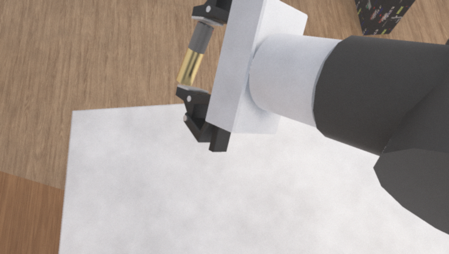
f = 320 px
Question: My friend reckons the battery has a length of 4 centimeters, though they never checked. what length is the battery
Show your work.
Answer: Depth: about 25.4 cm
Endpoints: (183, 83), (206, 24)
Apparent span = sqrt((206 - 183)^2 + (83 - 24)^2) = 63 px
Physical span = depth * apparent span / focal length = 25.4 * 63 / 320 = 5.0 cm
